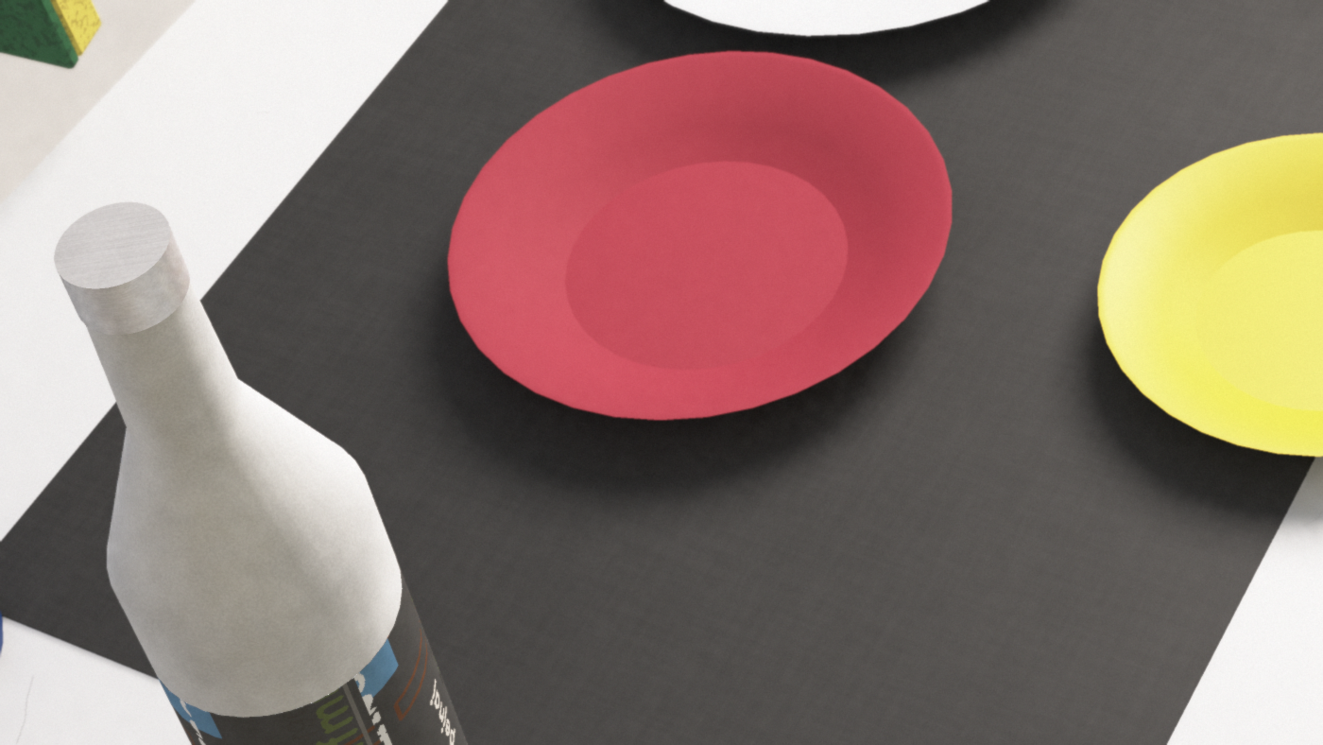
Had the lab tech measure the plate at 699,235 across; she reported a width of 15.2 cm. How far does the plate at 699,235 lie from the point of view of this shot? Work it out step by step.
Actual span = 15.2 cm (from the question)
Endpoints: (449, 286), (948, 184)
Span in the image = sqrt((948 - 449)^2 + (286 - 184)^2) = 509 px
Focal length: about 2910 px
Depth = focal length * actual span / span in the image = 2910 * 15.2 / 509 = 86.9 cm
